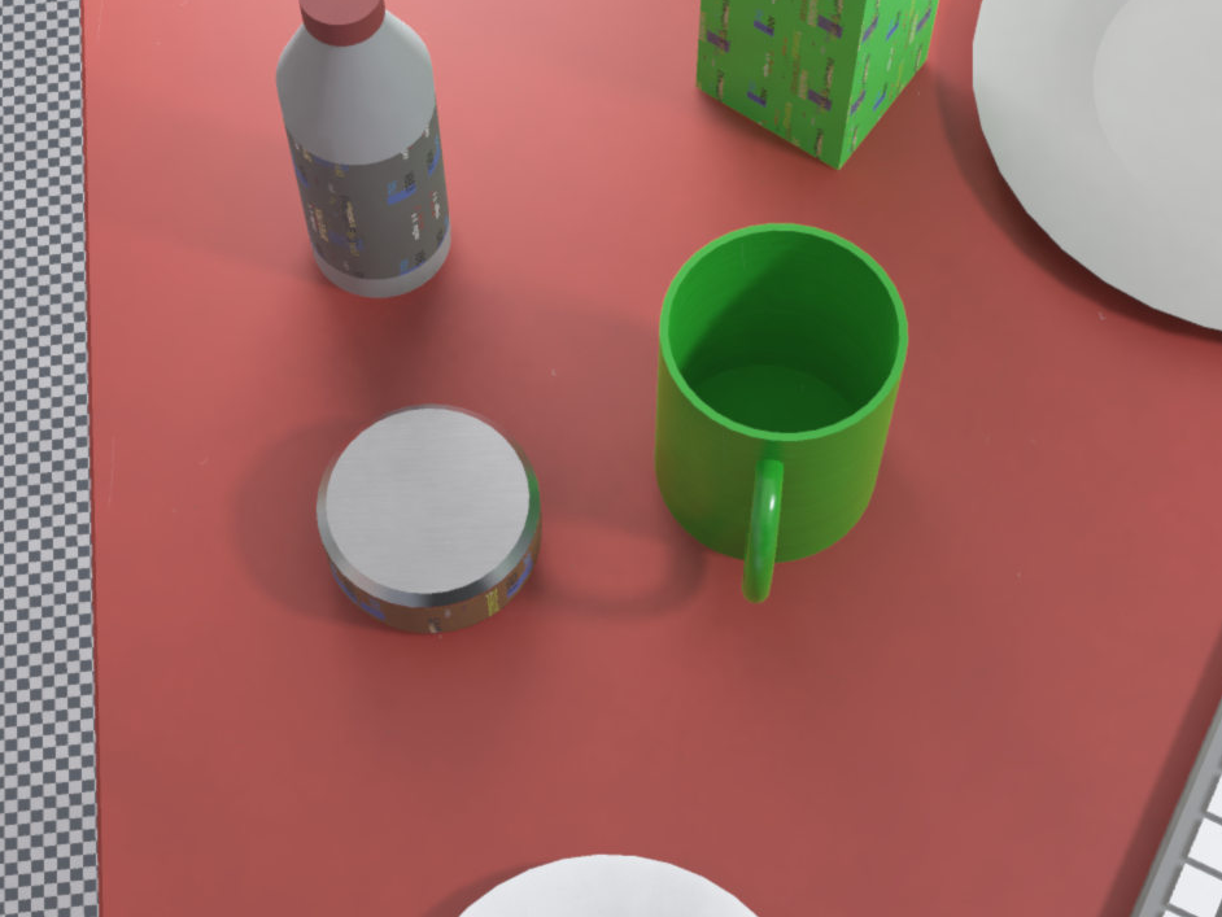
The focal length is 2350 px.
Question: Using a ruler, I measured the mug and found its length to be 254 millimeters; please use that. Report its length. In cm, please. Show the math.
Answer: Actual size: about 25.4 cm (given)
There's nothing to calculate: the length is 25.4 cm.
